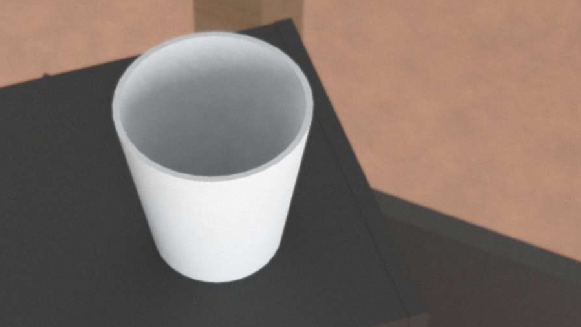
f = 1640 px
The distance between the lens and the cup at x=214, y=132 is 81 centimeters.
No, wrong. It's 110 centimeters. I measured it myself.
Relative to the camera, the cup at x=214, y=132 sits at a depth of 110 centimeters.
